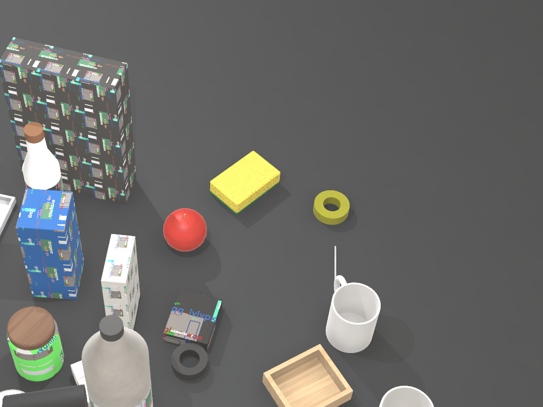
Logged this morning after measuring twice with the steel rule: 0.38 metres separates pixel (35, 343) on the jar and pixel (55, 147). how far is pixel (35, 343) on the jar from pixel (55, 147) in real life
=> 0.38 metres
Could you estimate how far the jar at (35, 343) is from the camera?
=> That's 1.43 metres.
